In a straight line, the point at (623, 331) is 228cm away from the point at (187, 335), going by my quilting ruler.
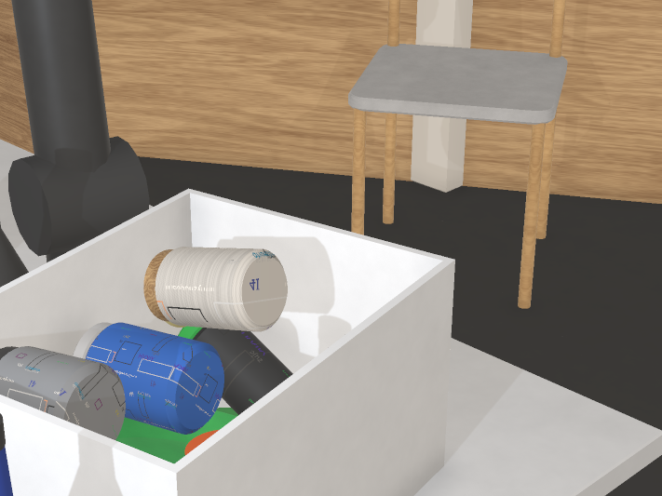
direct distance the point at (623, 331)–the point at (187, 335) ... 228cm
